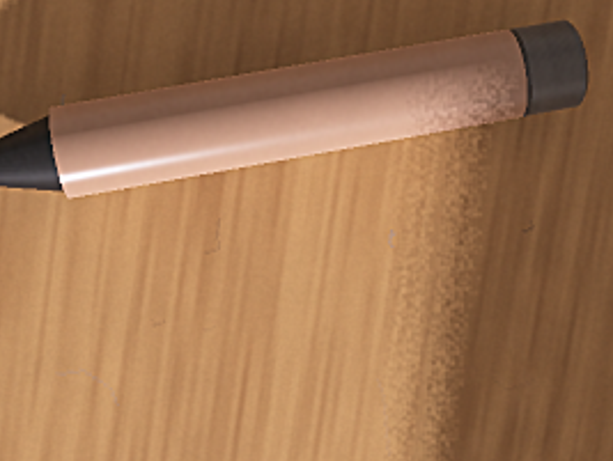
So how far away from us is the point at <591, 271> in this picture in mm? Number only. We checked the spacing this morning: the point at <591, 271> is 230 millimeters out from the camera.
230
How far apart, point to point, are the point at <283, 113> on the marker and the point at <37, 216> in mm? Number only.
53
